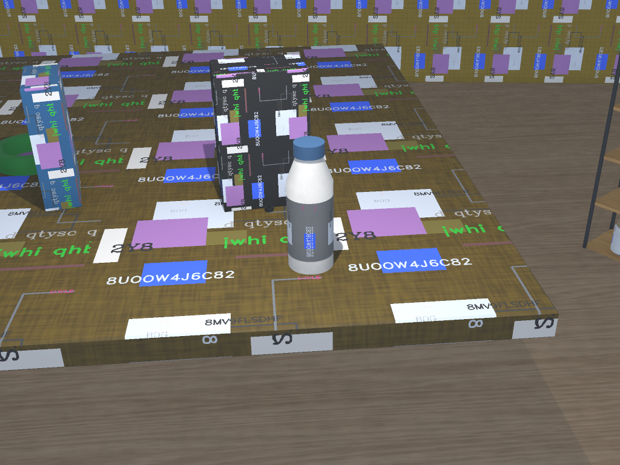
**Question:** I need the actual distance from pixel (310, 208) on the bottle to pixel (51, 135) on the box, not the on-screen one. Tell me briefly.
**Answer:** roughly 33.1 cm

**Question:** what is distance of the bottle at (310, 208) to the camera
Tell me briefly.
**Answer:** Around 69.1 cm.

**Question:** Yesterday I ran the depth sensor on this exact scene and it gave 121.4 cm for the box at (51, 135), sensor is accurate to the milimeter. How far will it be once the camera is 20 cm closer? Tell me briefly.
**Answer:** Going by the figure you gave, it's 101.4 cm.

